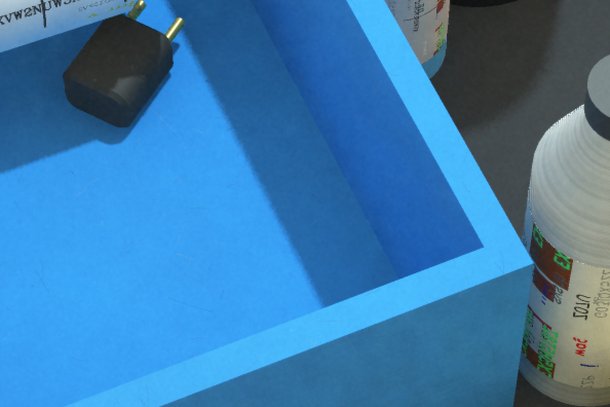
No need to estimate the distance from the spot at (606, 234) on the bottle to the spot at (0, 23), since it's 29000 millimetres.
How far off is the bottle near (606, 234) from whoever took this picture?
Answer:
It's 867 millimetres away.
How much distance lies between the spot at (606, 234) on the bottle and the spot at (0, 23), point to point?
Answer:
That 29000 millimetres doesn't fit this picture. I'd estimate 259 millimetres.
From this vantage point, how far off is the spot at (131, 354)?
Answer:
Around 979 millimetres.
